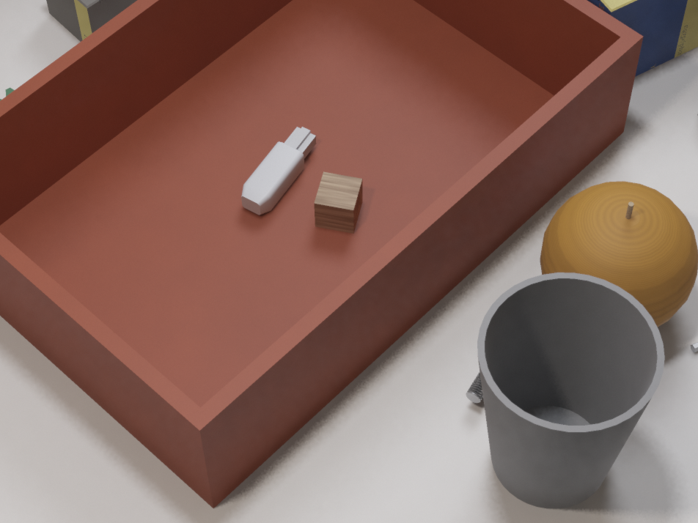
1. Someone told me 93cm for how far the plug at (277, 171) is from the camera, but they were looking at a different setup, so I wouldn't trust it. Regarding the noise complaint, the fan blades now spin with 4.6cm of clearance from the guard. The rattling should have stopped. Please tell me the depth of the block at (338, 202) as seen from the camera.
About 81.9cm
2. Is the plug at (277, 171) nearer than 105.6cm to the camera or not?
Yes
